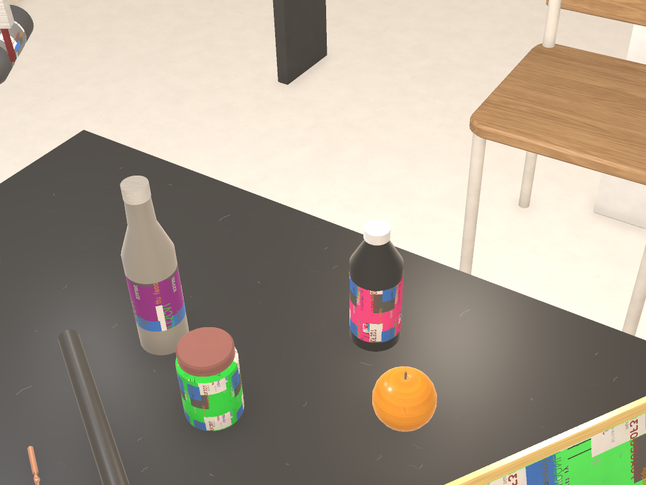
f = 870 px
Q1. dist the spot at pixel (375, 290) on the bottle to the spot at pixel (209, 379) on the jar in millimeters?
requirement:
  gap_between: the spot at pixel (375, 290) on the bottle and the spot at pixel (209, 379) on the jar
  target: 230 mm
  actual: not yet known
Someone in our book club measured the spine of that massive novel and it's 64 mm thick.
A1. 212 mm

